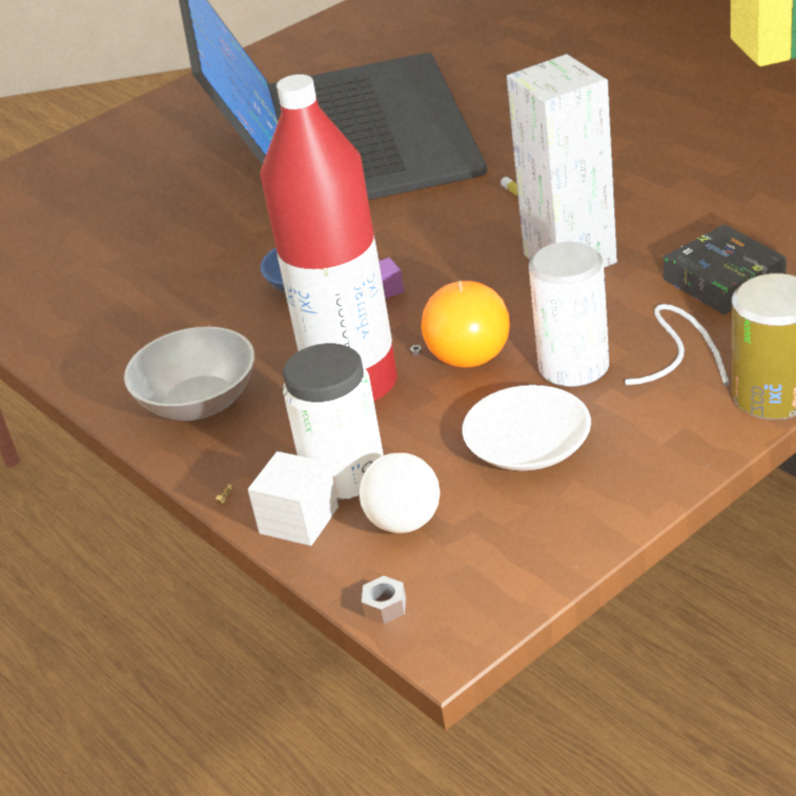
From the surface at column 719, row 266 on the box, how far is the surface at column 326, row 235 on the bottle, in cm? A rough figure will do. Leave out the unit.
41
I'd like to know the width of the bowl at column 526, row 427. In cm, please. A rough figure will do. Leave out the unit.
11
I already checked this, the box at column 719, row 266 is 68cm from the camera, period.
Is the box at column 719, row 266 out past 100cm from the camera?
no
